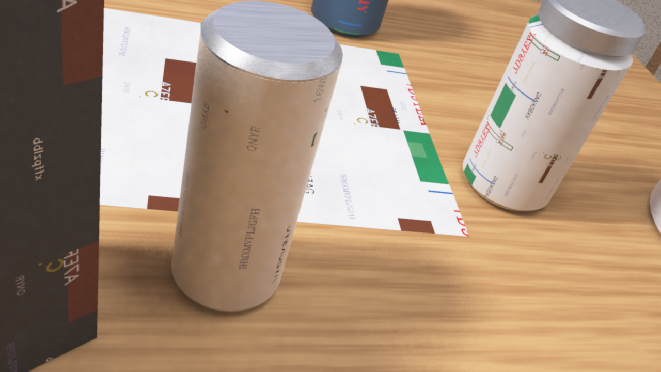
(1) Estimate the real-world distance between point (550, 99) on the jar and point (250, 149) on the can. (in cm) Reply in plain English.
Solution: Approximately 19.6 cm.
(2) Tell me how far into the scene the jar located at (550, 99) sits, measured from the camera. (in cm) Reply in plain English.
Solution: Approximately 36.4 cm.
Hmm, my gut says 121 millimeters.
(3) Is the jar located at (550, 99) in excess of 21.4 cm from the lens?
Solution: Yes
